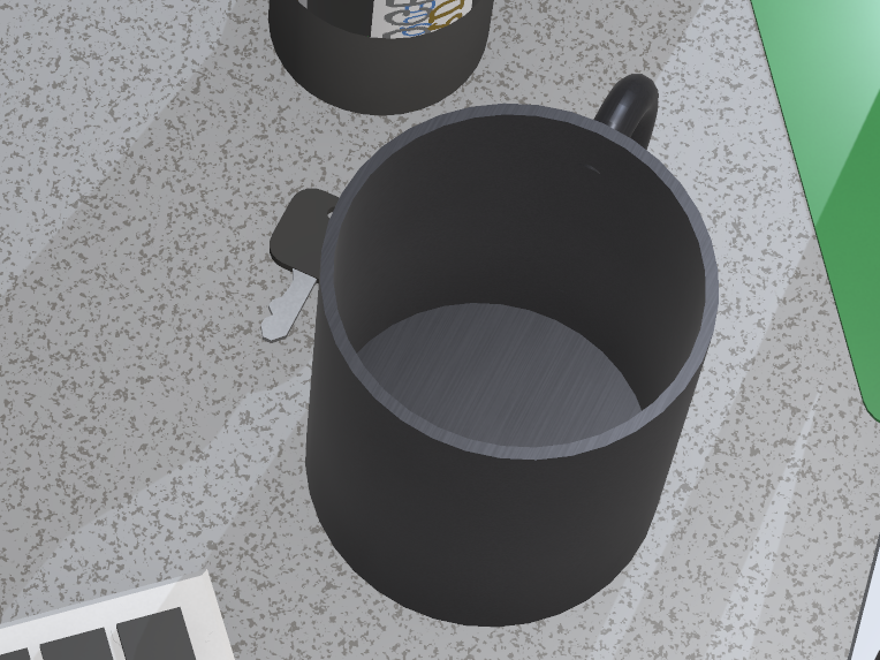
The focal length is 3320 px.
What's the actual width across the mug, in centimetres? 8.8 centimetres, roughly.
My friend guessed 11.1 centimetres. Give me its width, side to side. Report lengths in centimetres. Approximately 8.8 centimetres.
